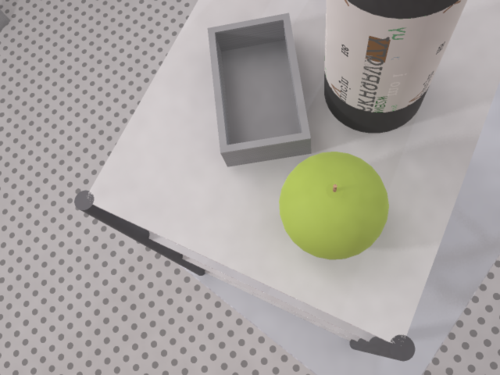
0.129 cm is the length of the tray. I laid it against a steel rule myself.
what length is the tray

It looks closer to 0.129 meters, so I'd double-check that 0.129 cm.

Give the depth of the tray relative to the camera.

0.435 meters

